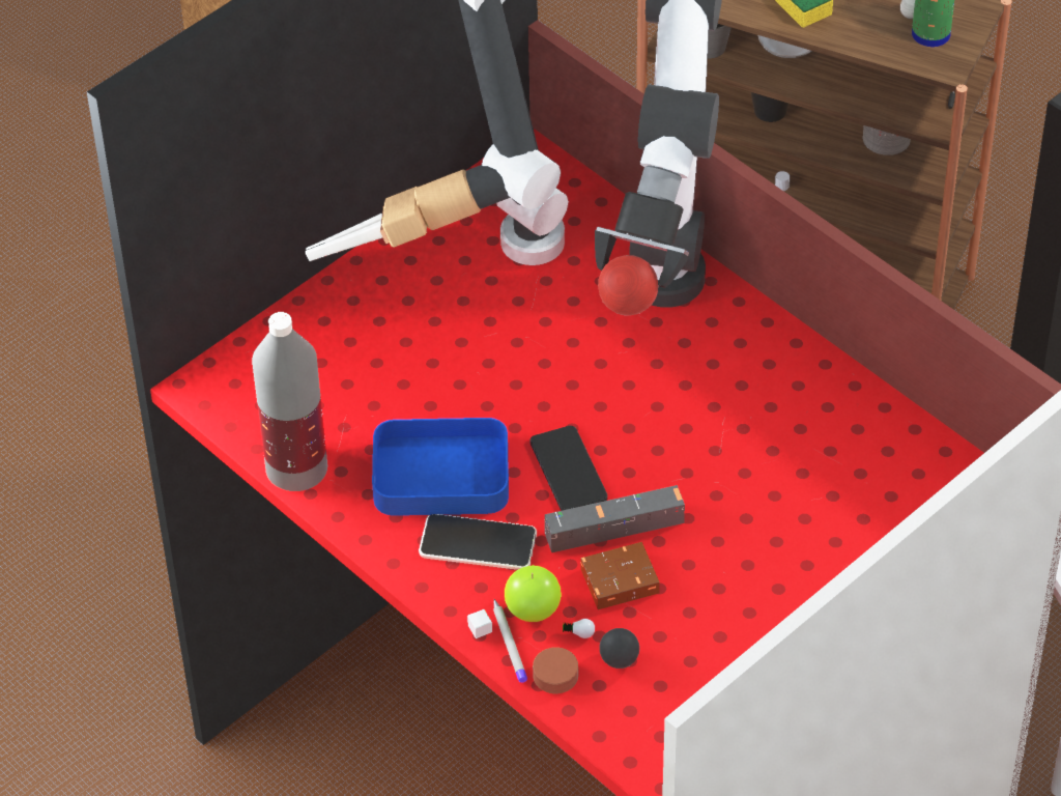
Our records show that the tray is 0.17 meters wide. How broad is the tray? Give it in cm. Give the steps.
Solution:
Real size: about 17.0 cm (your figure)
There's nothing to calculate: the width is 17.0 cm.
